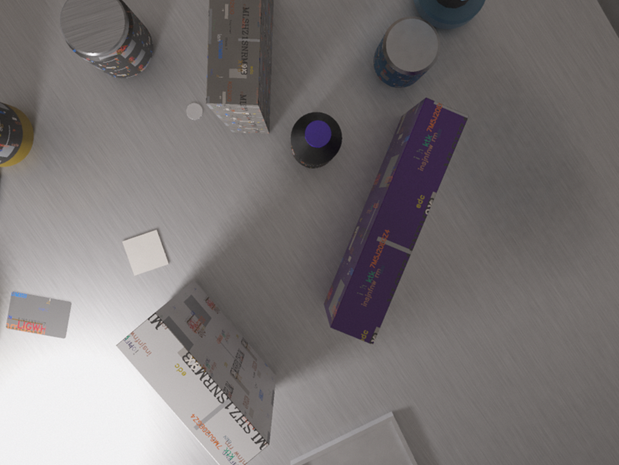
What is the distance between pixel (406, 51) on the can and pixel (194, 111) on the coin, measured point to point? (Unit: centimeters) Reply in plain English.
30.9 cm or so.
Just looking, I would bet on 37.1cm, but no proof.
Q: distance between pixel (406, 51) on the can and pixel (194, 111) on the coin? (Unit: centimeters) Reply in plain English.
30.9 cm or so.
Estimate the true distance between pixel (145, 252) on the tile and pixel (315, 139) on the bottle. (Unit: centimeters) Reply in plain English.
I get 33.6 cm.
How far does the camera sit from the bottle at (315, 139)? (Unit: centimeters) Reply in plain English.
80.2 cm or so.
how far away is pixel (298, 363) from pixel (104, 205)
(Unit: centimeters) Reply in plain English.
Estimated: 35.8 cm.
